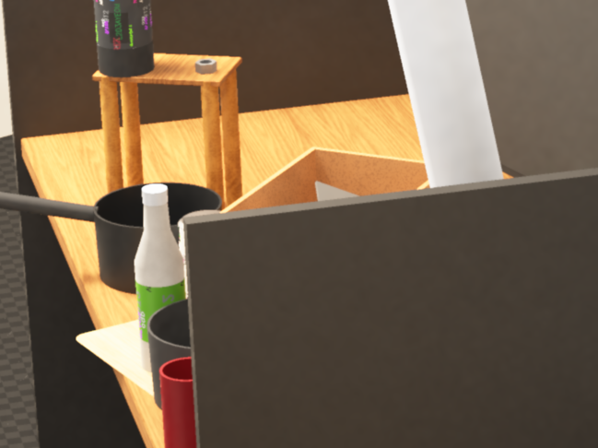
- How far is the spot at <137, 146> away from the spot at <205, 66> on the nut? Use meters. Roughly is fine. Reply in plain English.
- Between the spot at <205, 66> on the nut and the spot at <137, 146>, the distance is 0.2 meters.
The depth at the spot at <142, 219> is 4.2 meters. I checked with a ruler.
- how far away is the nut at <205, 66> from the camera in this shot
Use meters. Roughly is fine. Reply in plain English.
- Seen from the camera, the nut at <205, 66> lies at a depth of 4.2 meters.
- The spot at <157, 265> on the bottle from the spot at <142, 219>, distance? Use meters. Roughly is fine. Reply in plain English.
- The 3D distance between the spot at <157, 265> on the bottle and the spot at <142, 219> comes to 0.4 meters.
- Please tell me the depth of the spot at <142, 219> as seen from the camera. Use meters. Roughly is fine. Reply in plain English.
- The depth of the spot at <142, 219> is 4.2 meters.
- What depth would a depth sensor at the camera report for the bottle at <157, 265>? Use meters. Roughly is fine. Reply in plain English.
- The camera sees the bottle at <157, 265> at a depth of 3.8 meters.
